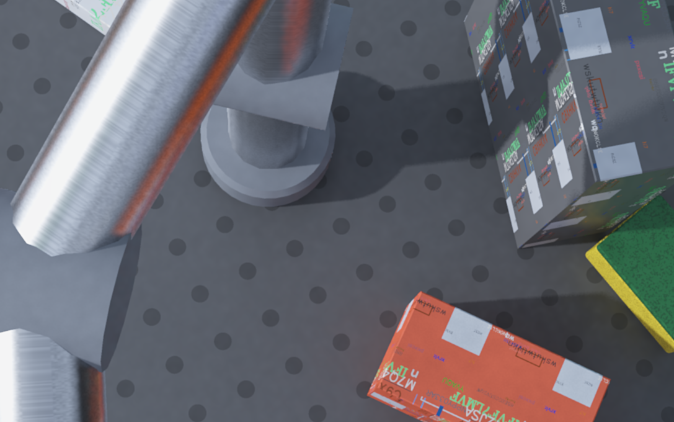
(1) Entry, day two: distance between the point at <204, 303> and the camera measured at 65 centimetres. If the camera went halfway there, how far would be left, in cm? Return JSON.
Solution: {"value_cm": 32.5}
